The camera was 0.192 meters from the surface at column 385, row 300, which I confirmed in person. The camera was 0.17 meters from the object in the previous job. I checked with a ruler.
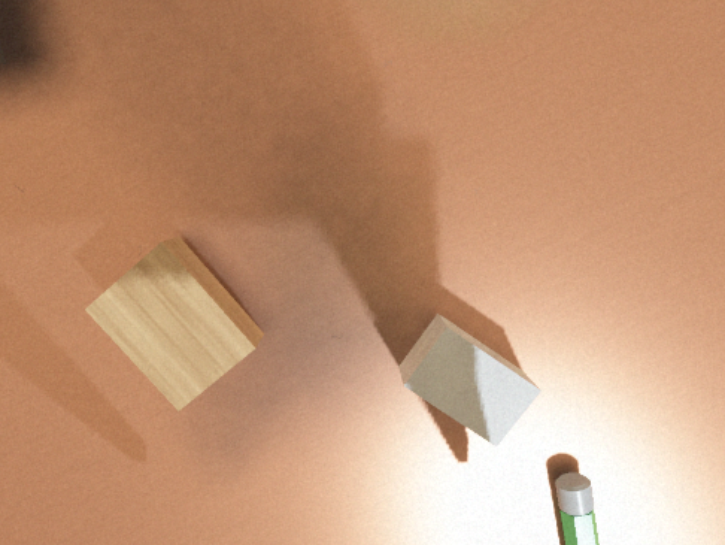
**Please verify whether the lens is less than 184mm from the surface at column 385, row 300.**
no

